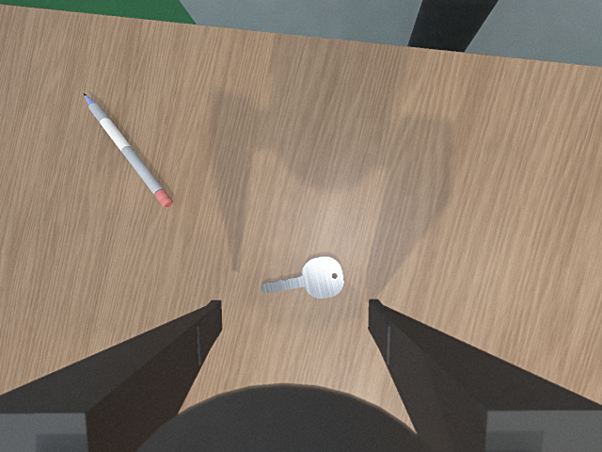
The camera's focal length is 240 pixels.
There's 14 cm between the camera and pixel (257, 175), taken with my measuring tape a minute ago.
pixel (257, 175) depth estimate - 14 cm.
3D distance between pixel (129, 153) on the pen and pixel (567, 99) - 23.6 cm.
